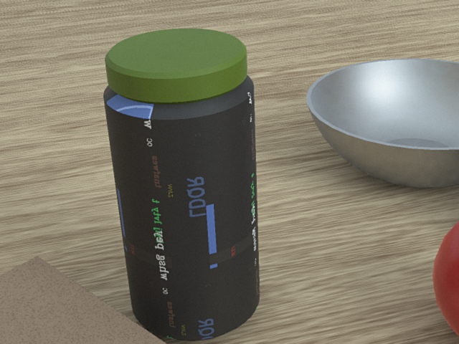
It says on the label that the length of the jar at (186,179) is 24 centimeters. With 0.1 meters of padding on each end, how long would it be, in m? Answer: 0.44 meters.
